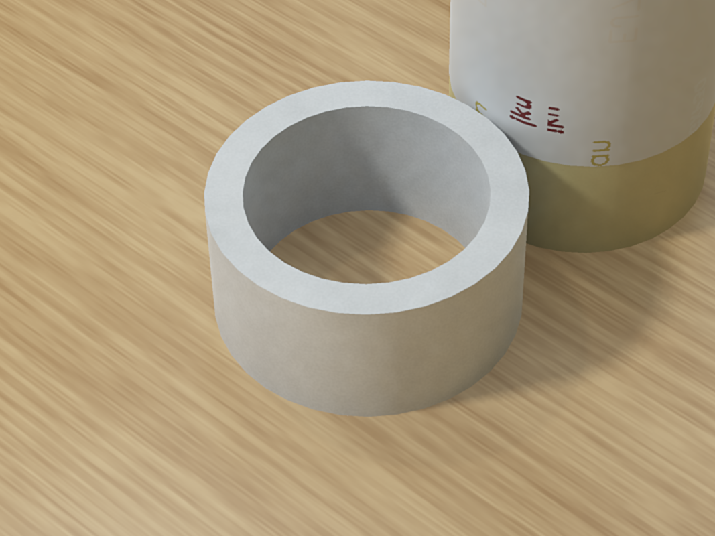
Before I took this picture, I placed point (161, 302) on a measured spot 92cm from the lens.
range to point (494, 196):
87cm.
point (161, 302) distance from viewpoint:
92cm.
